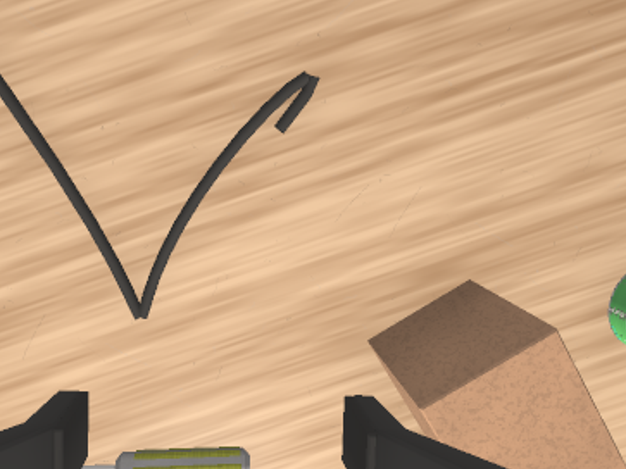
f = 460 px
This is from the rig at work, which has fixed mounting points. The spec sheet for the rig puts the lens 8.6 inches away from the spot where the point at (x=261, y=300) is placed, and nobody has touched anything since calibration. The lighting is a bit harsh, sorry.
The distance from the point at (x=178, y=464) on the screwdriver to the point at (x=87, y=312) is 3.3 inches.
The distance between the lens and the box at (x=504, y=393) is 7.4 inches.
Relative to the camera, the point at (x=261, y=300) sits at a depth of 8.6 inches.
